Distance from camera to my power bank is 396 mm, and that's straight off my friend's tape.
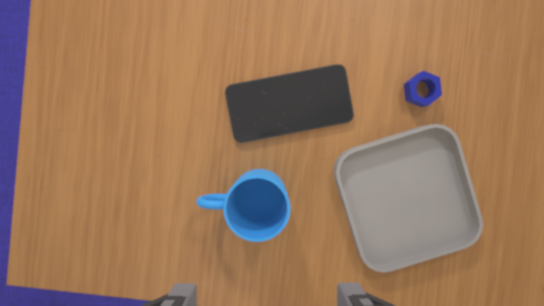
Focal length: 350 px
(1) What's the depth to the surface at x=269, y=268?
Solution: 462 mm
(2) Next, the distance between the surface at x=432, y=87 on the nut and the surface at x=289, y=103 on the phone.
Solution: 183 mm
